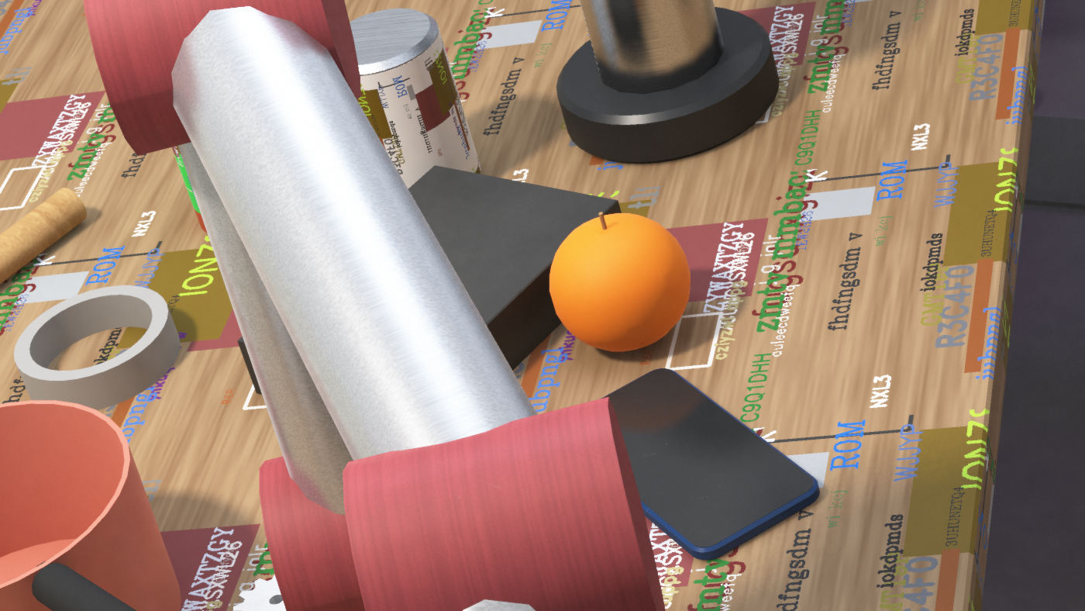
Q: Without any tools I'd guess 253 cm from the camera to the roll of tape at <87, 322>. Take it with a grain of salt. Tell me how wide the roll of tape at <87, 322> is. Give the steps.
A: Depth ~ 184.7 cm
Endpoints: (22, 379), (172, 319)
Apparent size = sqrt((172 - 22)**2 + (379 - 319)**2) = 162 px
Focal length ~ 3140 px
True size = depth * apparent size / focal length = 184.7 * 162 / 3140 = 9.5 cm
